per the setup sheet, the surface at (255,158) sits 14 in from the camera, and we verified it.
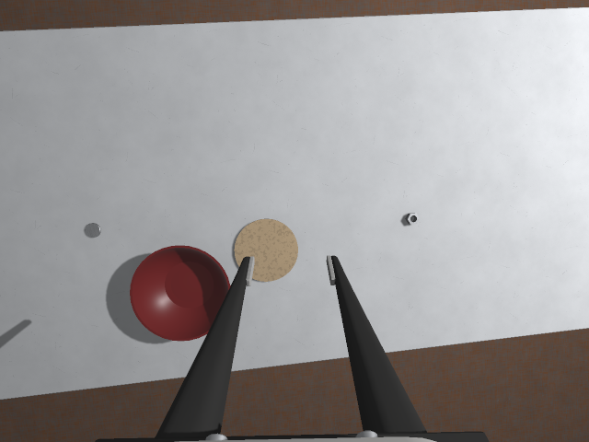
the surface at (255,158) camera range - 14 in
